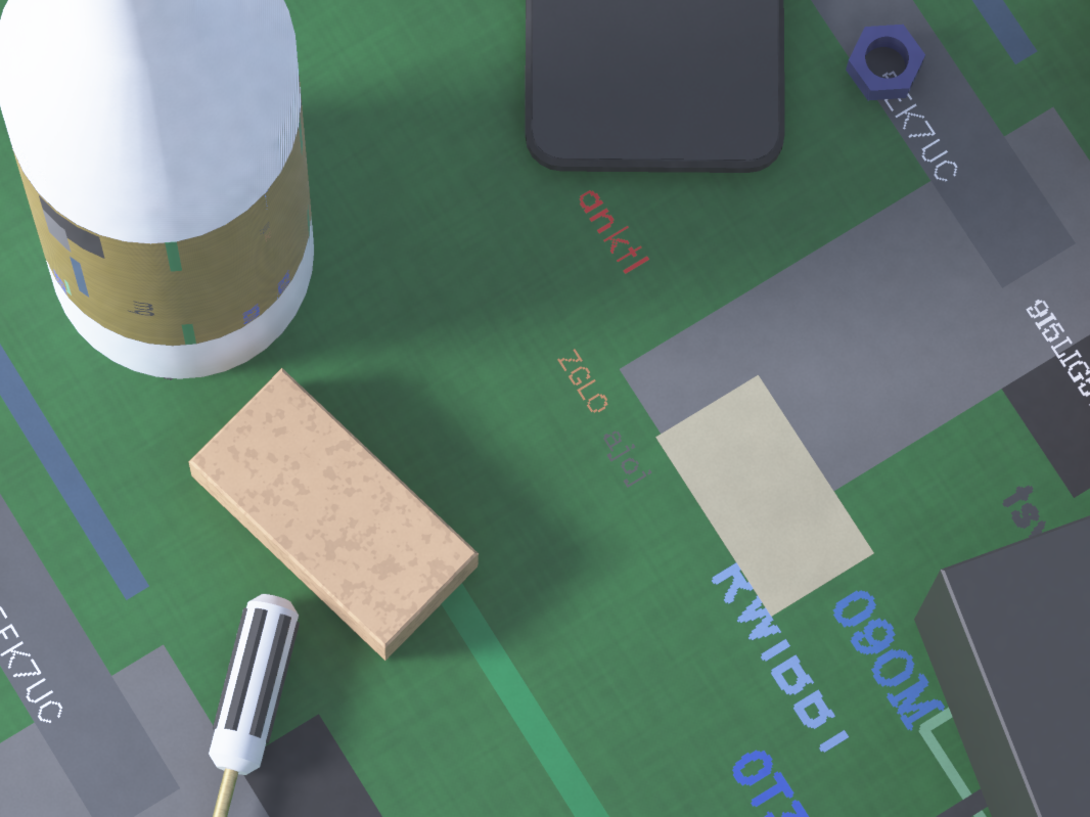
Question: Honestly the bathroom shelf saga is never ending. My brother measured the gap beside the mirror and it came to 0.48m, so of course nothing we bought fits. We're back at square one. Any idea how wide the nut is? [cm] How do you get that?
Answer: Depth ~ 141.4 cm
Opposite edges: (855, 47), (915, 77)
Span in the image = sqrt((915 - 855)**2 + (77 - 47)**2) = 67 px
Focal length ~ 4920 px
True span = depth * span in the image / focal length = 141.4 * 67 / 4920 = 1.9 cm
